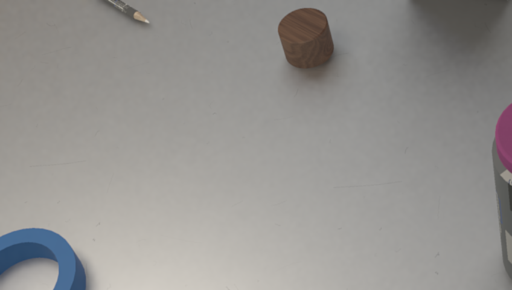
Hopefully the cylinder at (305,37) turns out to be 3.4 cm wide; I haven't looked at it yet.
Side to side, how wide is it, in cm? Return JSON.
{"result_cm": 4.5}
